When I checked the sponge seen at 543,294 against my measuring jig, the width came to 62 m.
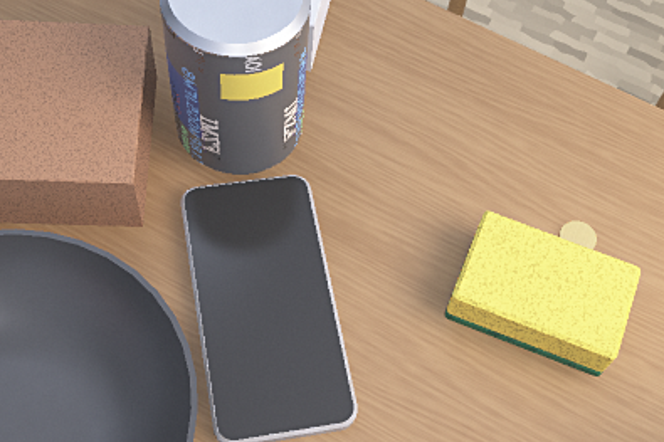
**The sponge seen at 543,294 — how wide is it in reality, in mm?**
Roughly 62 millimeters. The 62 m figure must have the wrong number or unit.

